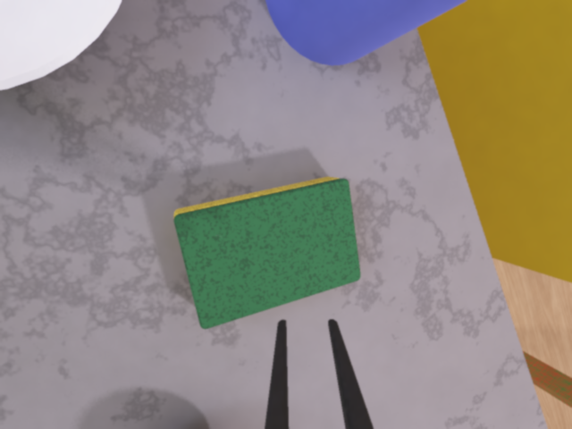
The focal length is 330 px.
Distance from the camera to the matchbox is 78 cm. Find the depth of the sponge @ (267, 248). About 17.6 cm from the camera.
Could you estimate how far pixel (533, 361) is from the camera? 122.3 cm or so.
